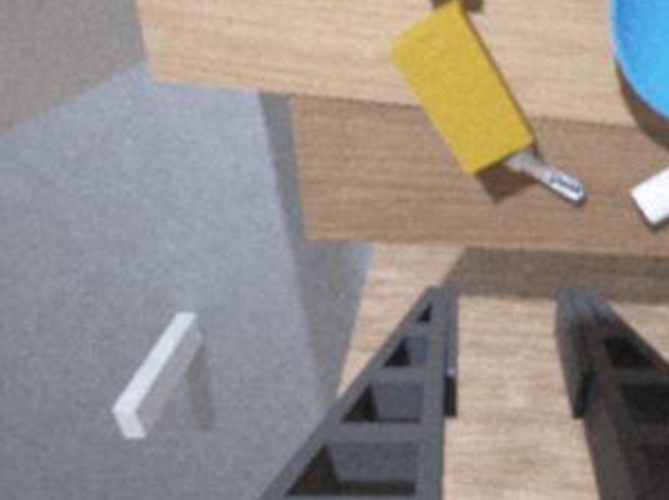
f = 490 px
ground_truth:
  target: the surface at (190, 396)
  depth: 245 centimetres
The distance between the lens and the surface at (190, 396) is 245 centimetres.
